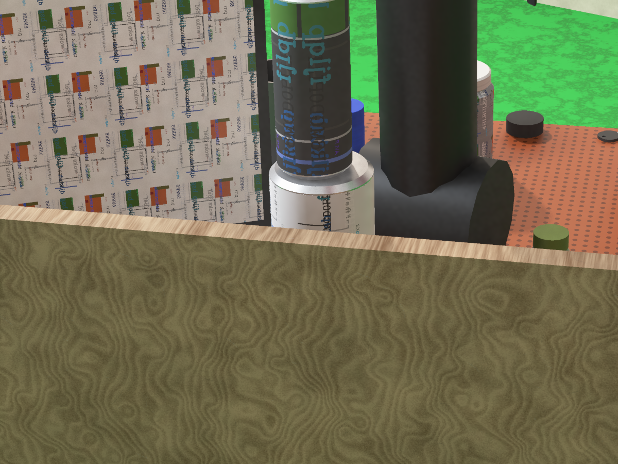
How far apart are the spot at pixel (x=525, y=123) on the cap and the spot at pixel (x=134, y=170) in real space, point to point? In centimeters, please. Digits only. 63.4
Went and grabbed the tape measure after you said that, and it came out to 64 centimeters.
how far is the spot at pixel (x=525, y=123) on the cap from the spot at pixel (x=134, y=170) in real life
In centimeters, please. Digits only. 64
